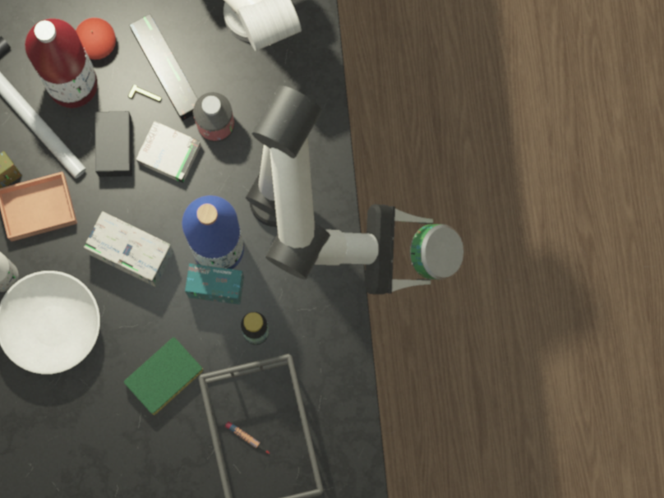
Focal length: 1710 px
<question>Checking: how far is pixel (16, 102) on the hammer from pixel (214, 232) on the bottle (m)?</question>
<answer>0.51 metres</answer>
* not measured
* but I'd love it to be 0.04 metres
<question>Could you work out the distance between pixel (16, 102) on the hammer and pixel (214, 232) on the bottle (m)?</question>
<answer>0.51 metres</answer>
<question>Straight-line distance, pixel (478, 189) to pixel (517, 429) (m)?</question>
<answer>0.53 metres</answer>
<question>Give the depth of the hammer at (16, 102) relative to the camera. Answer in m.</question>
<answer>2.93 metres</answer>
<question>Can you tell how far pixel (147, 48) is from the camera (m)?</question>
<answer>2.93 metres</answer>
